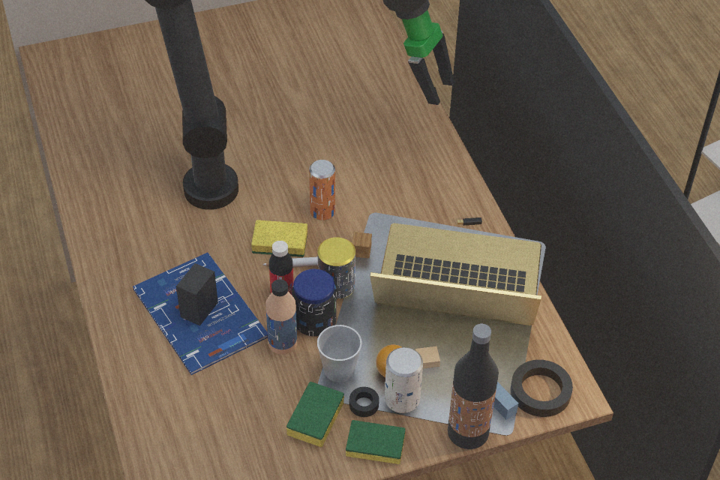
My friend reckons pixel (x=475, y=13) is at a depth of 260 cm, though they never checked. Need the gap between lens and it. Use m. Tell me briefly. 3.32 meters or so.
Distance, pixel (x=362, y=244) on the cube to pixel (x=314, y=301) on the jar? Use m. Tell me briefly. Just about 0.24 meters.
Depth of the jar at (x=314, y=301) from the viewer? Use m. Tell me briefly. Maybe 2.4 meters.
